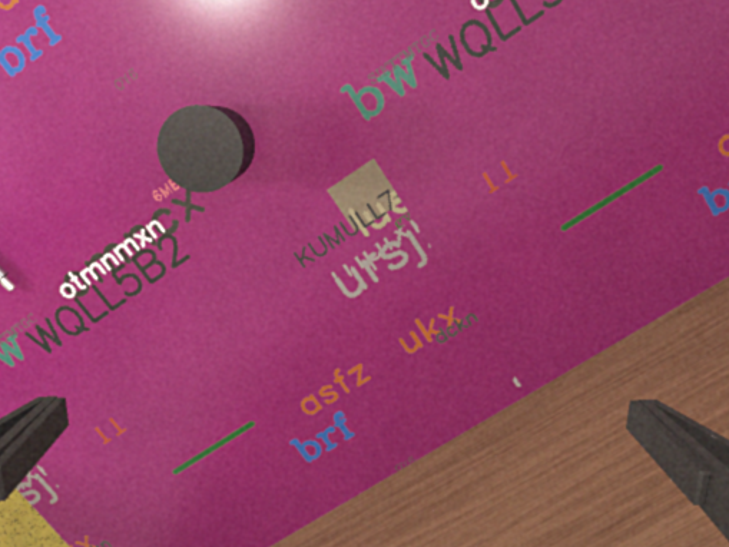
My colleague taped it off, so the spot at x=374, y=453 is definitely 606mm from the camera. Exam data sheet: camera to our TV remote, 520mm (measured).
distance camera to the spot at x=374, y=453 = 606mm
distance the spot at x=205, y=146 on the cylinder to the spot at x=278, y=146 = 87mm
